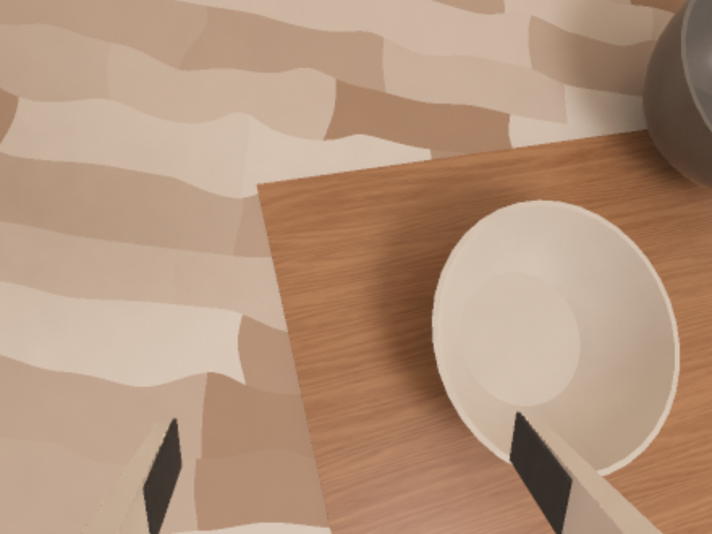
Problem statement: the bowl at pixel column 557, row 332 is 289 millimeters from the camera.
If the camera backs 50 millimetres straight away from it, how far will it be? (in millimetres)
Going by the figure you gave, it's 339 millimetres.
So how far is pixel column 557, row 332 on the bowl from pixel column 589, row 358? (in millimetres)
23 millimetres
